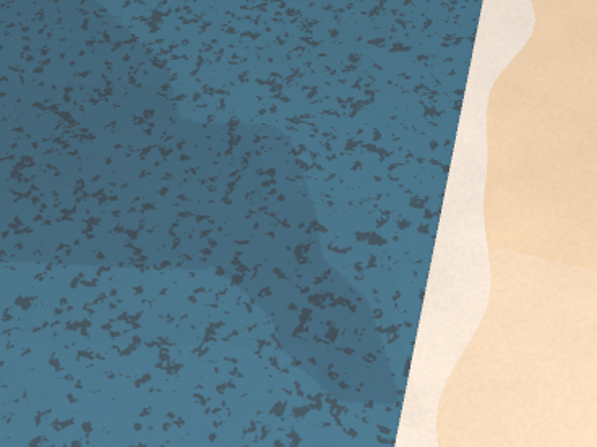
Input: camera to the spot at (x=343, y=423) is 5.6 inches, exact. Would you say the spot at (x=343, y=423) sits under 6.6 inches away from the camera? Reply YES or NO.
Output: YES
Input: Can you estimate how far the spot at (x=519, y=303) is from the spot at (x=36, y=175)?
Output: Straight line: 2.8 inches.
